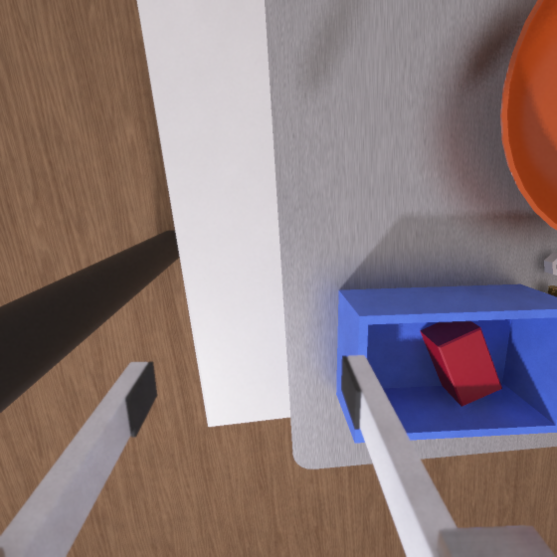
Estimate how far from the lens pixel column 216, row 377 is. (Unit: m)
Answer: Approx. 0.286 metres.
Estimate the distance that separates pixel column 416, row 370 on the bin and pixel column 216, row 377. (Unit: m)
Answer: Approx. 0.159 metres.
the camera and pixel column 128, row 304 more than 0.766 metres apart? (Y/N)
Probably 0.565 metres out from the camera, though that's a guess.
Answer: Y.
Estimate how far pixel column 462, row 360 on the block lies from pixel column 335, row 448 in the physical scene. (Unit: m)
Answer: Approx. 0.129 metres.
